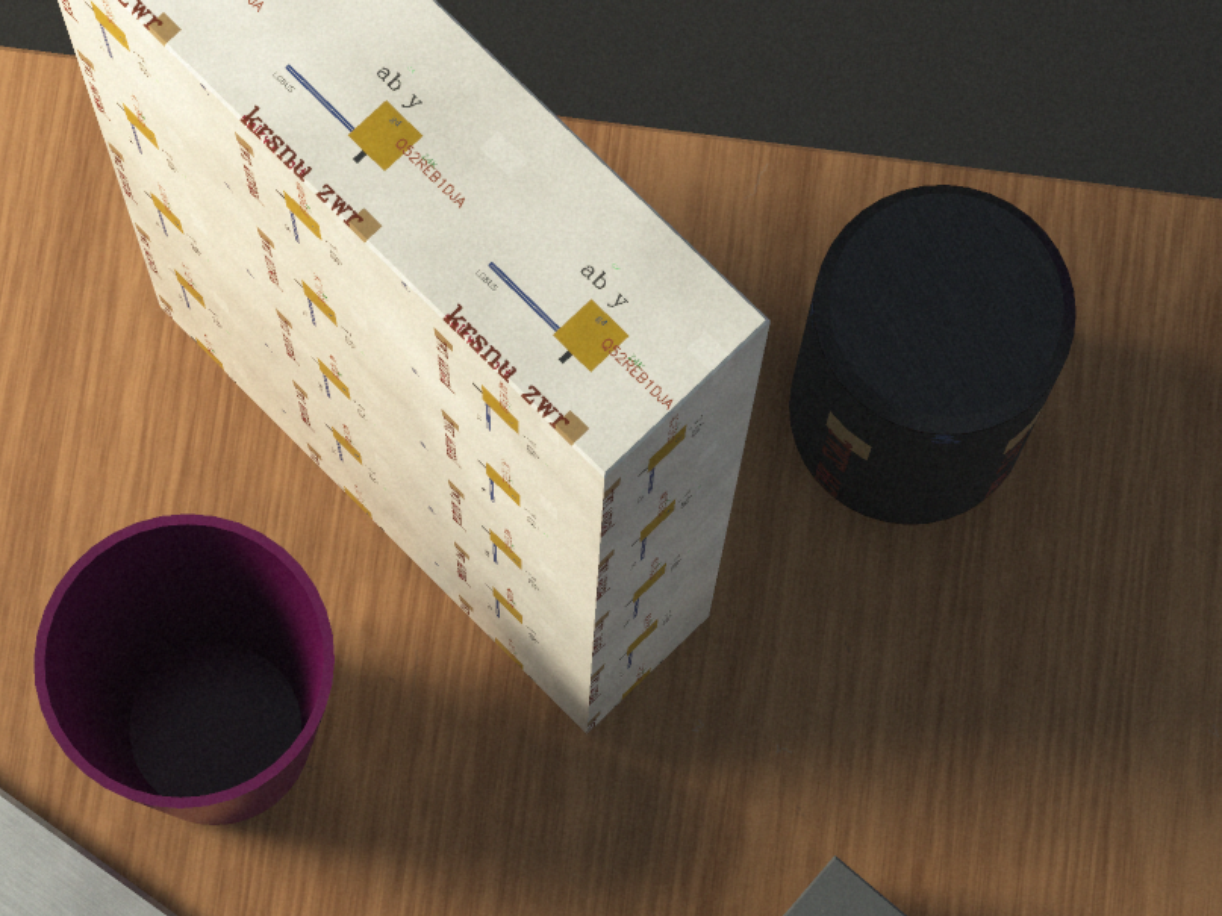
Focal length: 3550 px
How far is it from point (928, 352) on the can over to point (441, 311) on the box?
0.236 metres
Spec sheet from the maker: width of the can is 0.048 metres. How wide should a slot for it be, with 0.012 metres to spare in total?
0.06 metres
